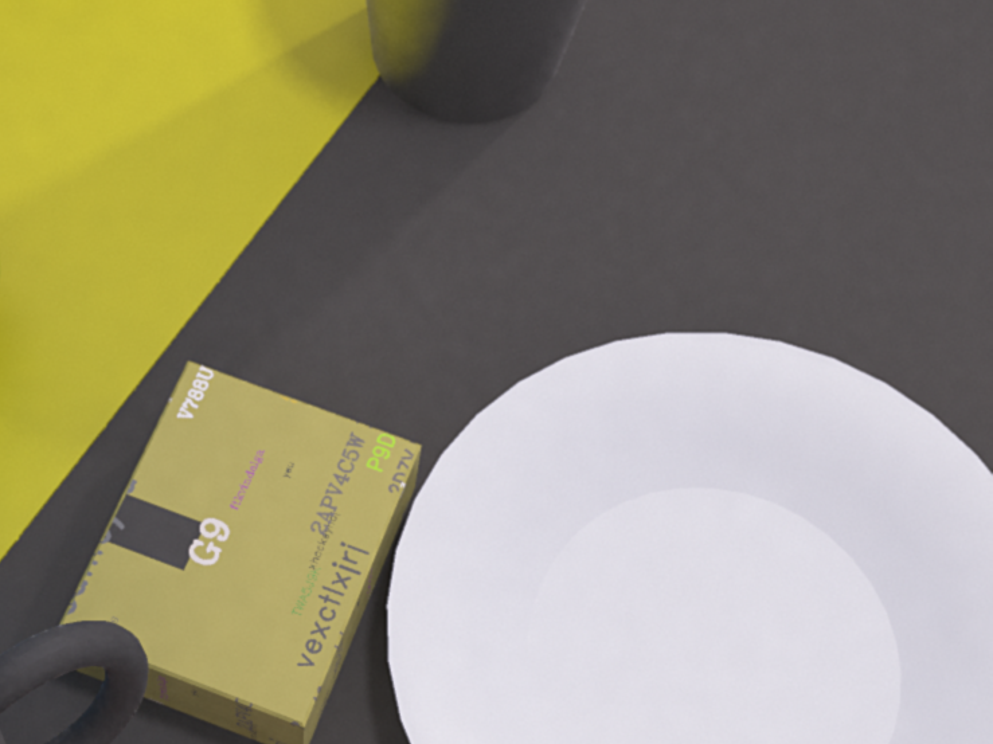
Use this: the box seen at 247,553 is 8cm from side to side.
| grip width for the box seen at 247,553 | 8cm |
